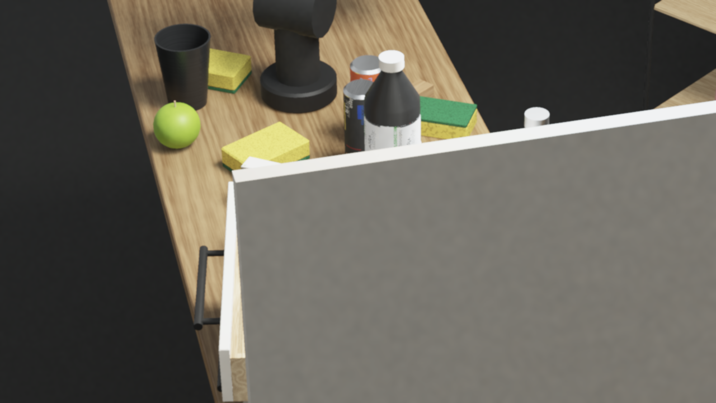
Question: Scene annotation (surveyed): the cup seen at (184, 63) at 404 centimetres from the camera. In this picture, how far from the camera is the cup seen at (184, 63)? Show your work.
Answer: Depth = 404.0 cm, as given
So the depth is 404.0 cm.
